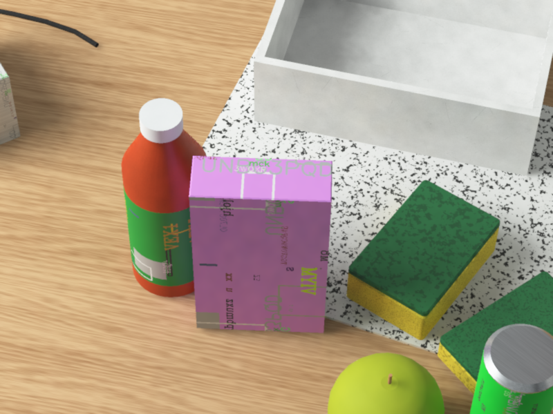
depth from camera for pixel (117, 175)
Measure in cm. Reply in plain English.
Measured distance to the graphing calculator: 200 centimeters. It's roughly 124.6 centimeters from the lens.
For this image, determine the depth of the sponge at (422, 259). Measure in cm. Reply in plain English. About 114.6 centimeters from the camera.
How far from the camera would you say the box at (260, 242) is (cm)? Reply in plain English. I'd say 106.2 centimeters.
